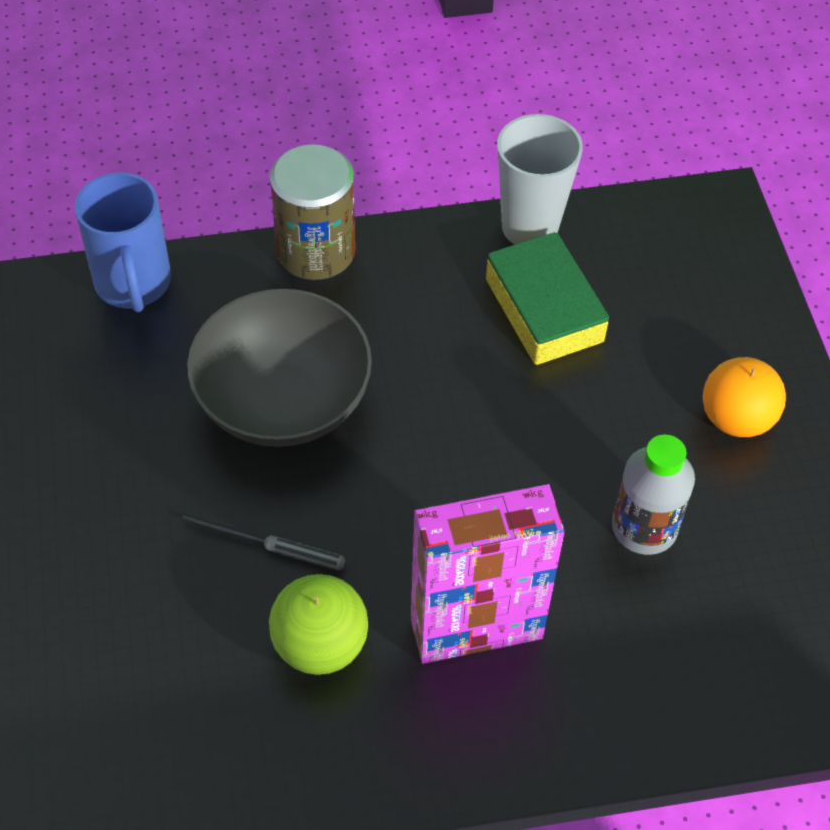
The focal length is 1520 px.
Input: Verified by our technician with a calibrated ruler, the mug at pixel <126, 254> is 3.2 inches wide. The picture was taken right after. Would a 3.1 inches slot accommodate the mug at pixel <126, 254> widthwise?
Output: nope
